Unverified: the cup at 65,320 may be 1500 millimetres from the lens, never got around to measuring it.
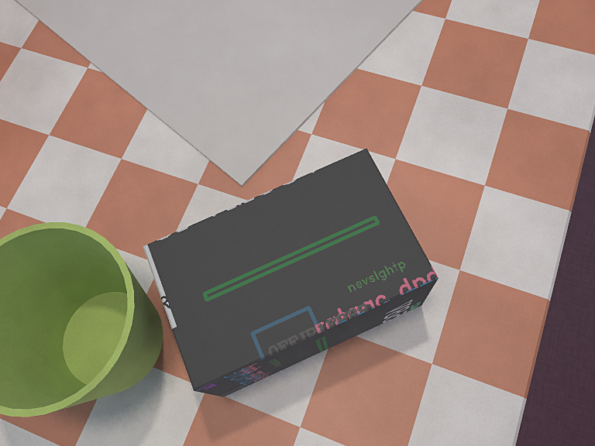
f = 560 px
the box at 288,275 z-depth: 255 millimetres
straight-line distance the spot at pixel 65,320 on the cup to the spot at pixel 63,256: 54 millimetres
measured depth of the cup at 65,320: 316 millimetres
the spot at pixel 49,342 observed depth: 304 millimetres
